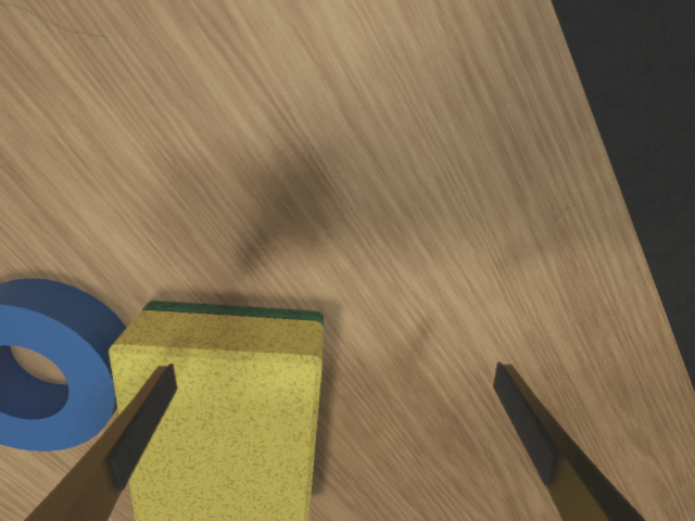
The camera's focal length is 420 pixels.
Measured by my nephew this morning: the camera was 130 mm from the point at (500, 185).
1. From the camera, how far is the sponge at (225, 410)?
approximately 126 mm
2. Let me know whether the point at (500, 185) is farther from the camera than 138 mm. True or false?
false
